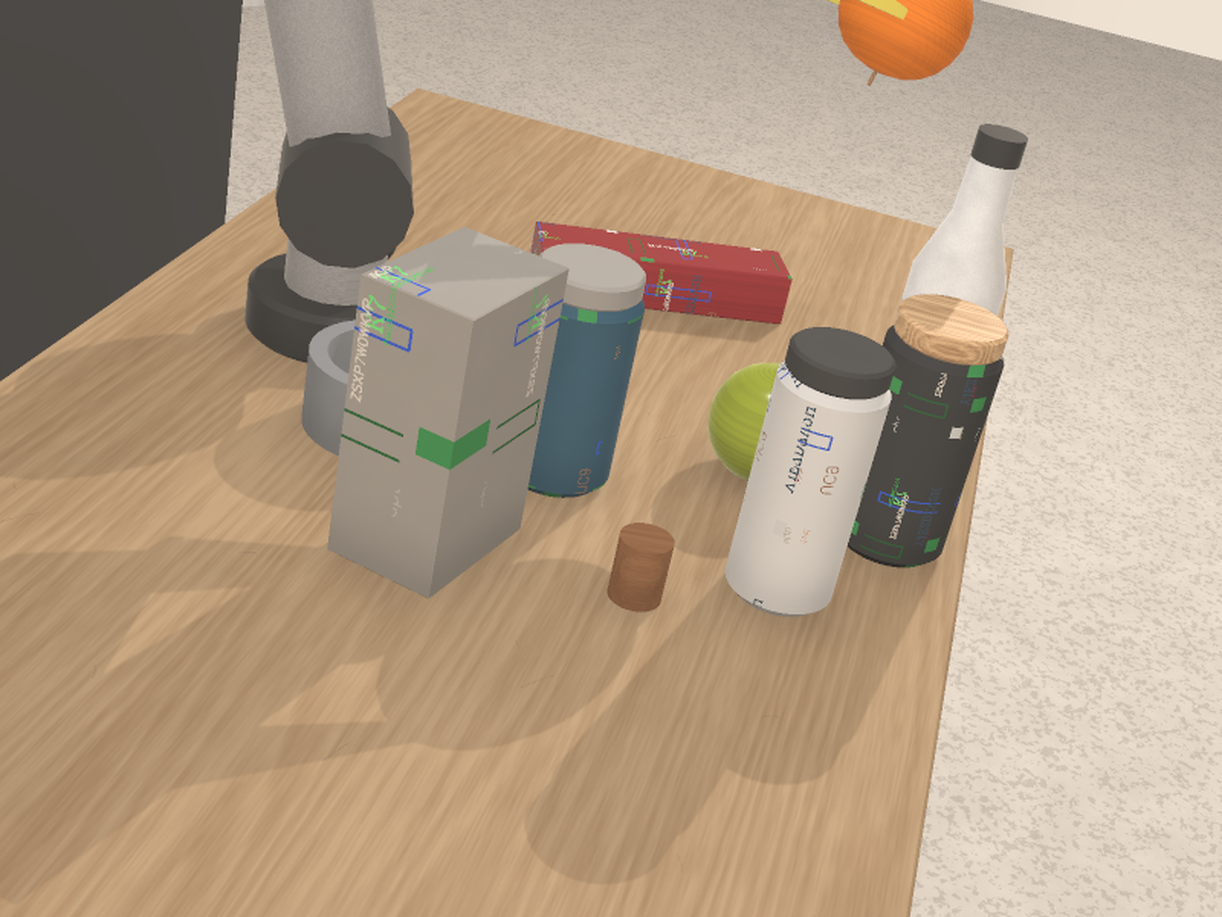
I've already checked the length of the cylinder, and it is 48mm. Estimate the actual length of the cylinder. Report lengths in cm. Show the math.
Physical size = 4.8 cm (as stated)
No estimate is needed, so the answer is 4.8 cm.
